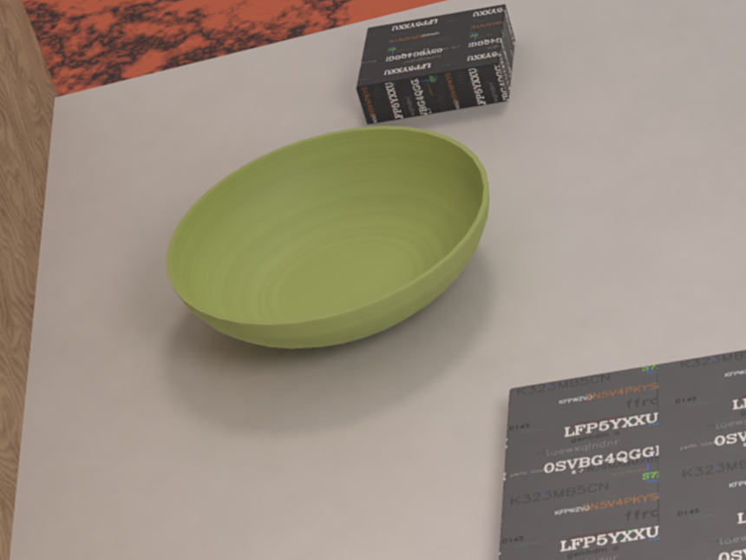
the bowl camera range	1.6 m.
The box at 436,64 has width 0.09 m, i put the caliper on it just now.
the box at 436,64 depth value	1.57 m.
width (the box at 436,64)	0.09 m.
